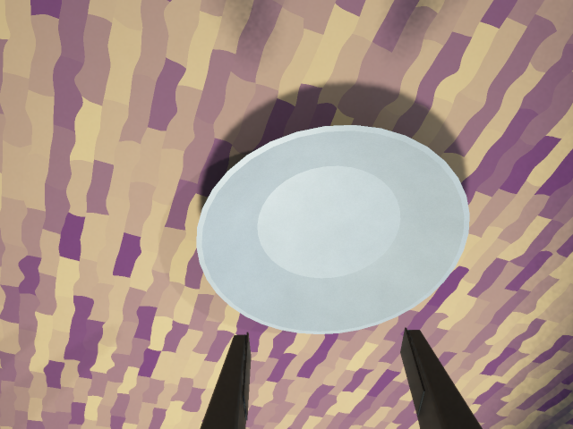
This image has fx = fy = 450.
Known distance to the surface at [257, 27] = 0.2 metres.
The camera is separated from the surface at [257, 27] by 0.2 metres.
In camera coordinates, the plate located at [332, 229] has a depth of 0.27 metres.
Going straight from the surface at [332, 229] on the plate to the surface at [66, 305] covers 0.18 metres.
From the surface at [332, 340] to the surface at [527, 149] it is 0.19 metres.
